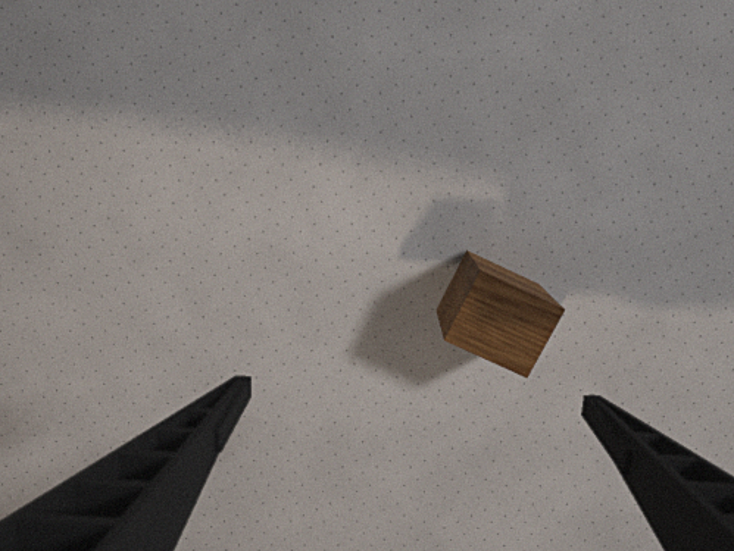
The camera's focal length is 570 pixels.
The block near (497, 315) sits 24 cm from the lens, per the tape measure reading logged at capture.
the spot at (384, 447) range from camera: 30 cm
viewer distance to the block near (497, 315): 24 cm
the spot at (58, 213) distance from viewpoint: 28 cm
